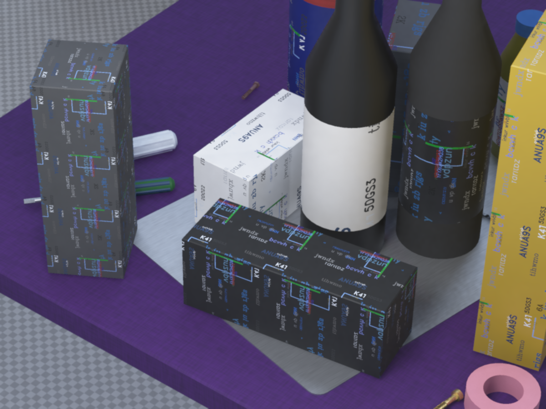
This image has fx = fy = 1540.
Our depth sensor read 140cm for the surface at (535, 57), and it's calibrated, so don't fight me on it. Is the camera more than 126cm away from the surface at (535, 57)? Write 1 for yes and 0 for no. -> 1
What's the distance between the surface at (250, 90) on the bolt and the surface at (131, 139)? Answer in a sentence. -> The distance from the surface at (250, 90) on the bolt to the surface at (131, 139) is 33.7cm.
